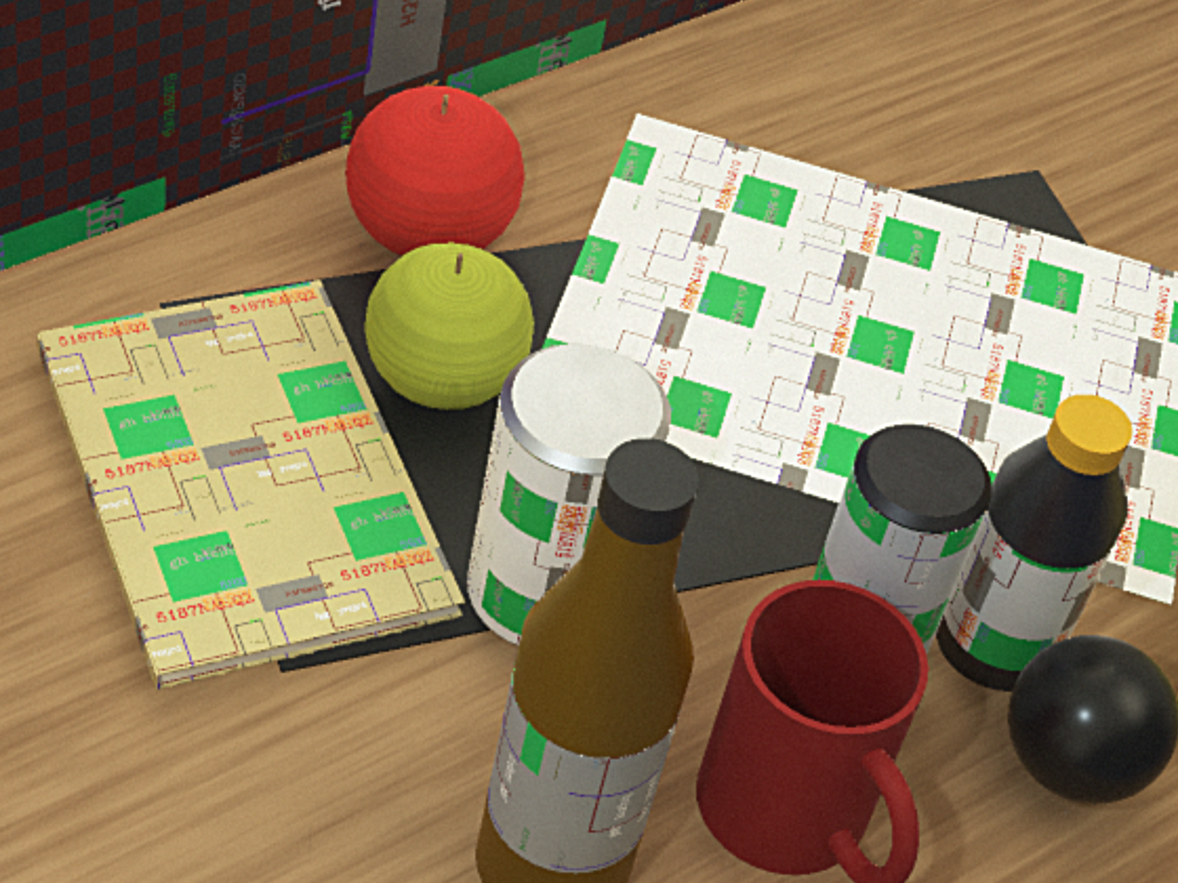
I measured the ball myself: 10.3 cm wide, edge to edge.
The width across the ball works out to 10.3 cm.
